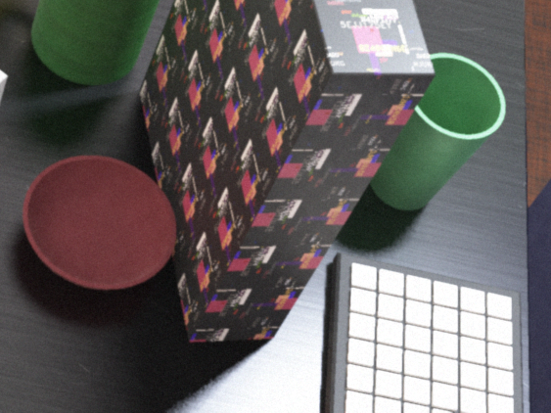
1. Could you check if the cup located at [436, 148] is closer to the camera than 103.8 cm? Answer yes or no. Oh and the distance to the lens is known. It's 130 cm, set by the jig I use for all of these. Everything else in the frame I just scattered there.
No.
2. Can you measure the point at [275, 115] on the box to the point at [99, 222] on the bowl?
I get 25.3 cm.
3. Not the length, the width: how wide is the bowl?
11.4 cm
